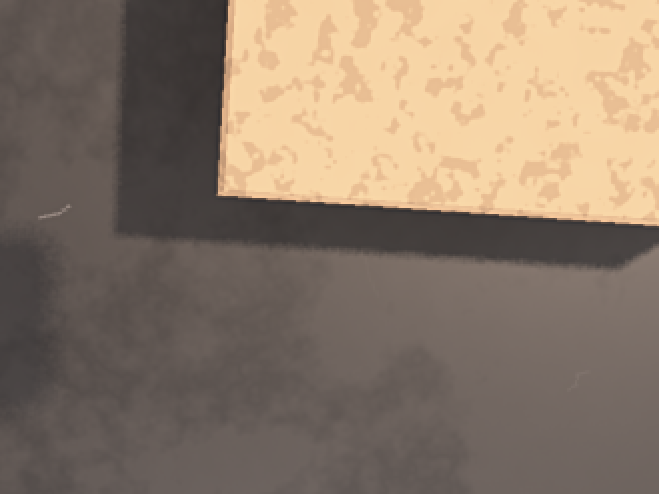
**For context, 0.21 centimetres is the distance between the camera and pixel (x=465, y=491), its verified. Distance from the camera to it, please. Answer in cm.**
It looks closer to 18.3 centimetres, so I'd double-check that 0.21 centimetres.

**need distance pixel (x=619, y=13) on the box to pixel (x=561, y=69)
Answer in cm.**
Looks like 0.9 centimetres.

